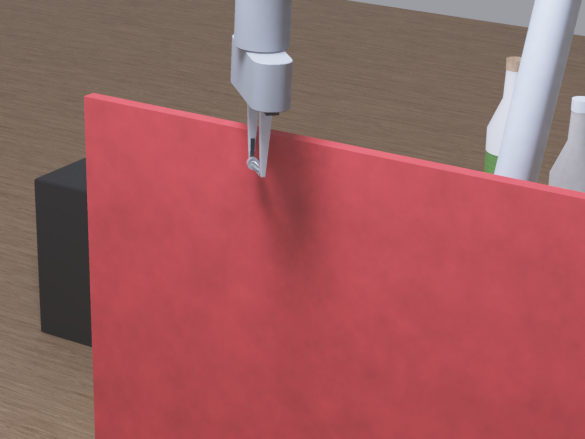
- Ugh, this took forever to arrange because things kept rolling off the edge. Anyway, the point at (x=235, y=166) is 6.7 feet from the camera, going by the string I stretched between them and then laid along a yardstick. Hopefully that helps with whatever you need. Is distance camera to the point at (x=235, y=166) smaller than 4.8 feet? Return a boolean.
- False
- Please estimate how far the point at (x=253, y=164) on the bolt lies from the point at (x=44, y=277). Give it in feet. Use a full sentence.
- The direct distance between the point at (x=253, y=164) on the bolt and the point at (x=44, y=277) works out to 7.2 feet.
